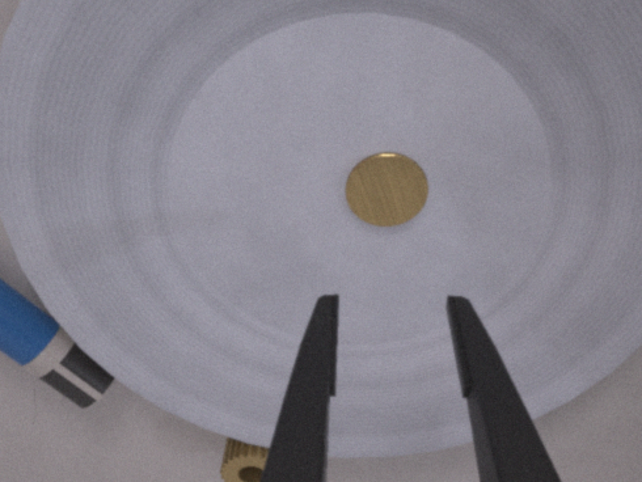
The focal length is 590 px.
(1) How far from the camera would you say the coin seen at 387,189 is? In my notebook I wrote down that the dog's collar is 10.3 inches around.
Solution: That's 7 inches.
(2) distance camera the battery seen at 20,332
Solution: 8 inches from the camera.
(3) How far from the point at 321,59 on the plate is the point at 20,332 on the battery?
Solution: That's roughly 5.4 inches.
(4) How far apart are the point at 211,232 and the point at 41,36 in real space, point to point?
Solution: approx 2.9 inches
